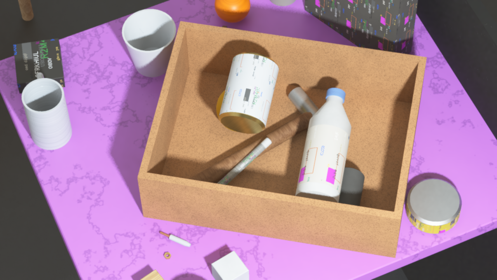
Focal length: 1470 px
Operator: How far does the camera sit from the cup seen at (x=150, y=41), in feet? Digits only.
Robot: 8.1
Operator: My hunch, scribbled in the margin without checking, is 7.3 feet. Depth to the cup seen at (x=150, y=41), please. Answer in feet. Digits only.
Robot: 8.1
